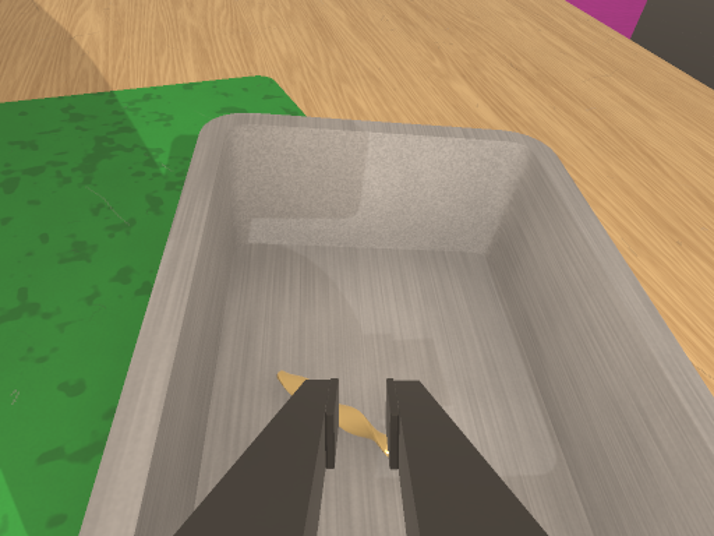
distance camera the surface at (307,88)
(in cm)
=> The surface at (307,88) is at a depth of 29.6 cm.
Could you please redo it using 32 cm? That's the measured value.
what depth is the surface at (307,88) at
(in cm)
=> Along the camera's viewing axis, the surface at (307,88) is 32 cm out.
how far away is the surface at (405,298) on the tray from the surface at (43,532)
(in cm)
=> In the real scene, the surface at (405,298) on the tray and the surface at (43,532) are separated by 12.4 cm, point to point.
